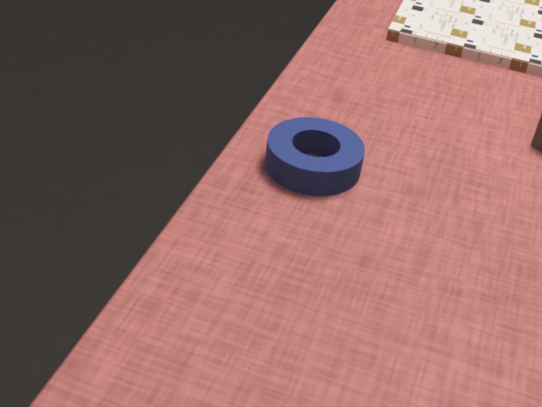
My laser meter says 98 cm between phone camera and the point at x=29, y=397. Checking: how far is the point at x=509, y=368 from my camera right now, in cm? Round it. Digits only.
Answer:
33
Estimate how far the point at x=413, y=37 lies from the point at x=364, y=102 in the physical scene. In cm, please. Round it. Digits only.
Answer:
9
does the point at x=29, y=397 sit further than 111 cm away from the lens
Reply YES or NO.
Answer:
NO
